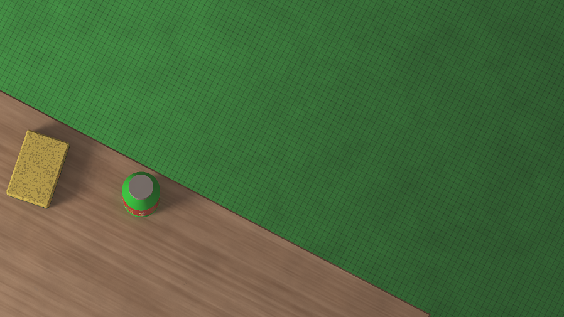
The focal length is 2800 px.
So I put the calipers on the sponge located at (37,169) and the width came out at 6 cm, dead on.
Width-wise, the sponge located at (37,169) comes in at 6 cm.
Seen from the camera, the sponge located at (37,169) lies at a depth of 371 cm.
